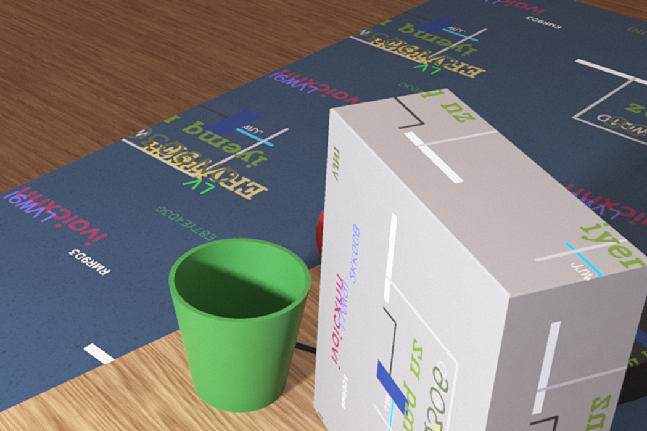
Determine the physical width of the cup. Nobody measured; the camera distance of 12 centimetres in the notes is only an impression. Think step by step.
Depth ≈ 58.7 cm
Opposite edges: (175, 308), (297, 338)
Span in pixels = √((297 − 175)² + (338 − 308)²) = 126 px
Focal length ≈ 1060 px
Actual span = depth × span in pixels / focal length = 58.7 × 126 / 1060 = 7.0 cm
